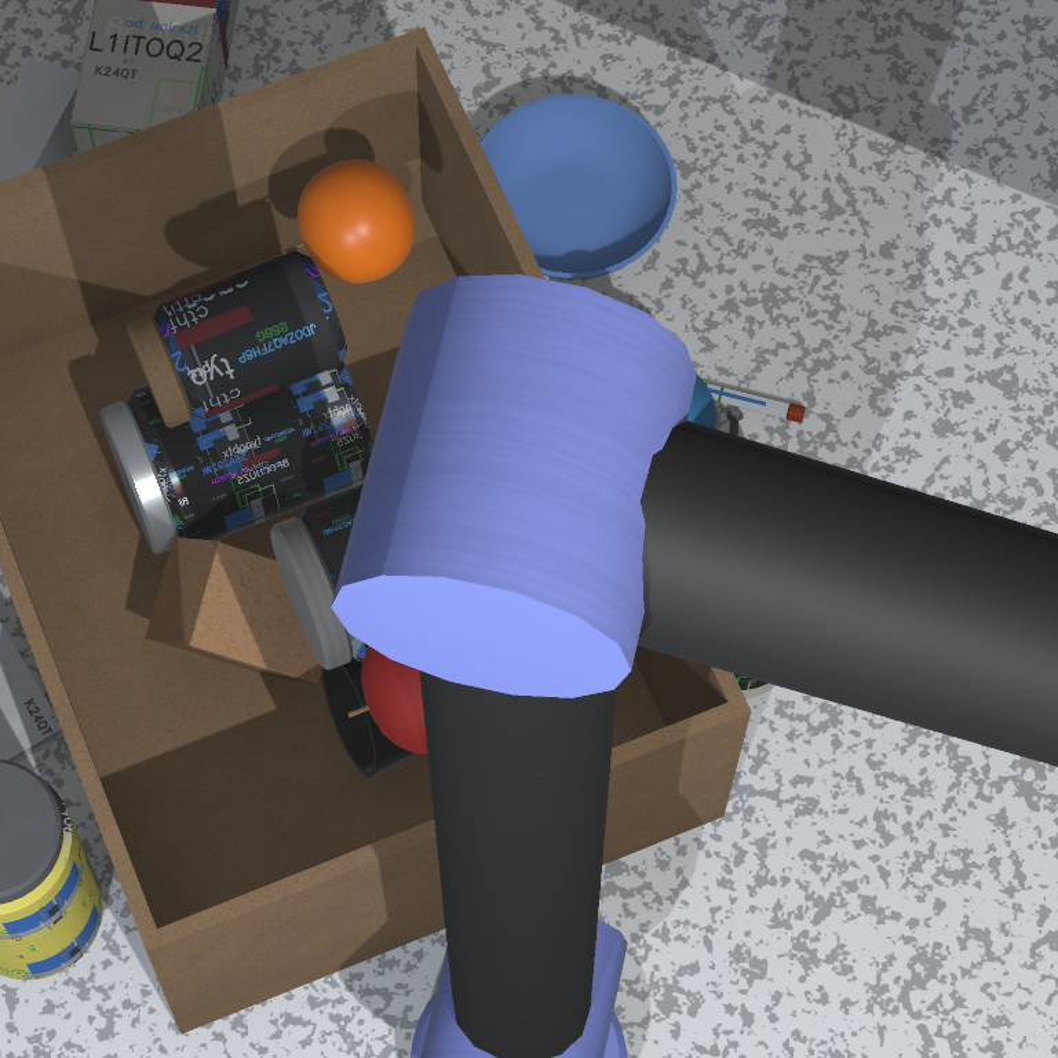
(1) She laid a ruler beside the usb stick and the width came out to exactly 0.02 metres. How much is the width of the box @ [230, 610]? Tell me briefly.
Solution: Around 0.08 metres, I'd say.
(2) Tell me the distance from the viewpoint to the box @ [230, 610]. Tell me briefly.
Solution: Close to 1.5 metres.
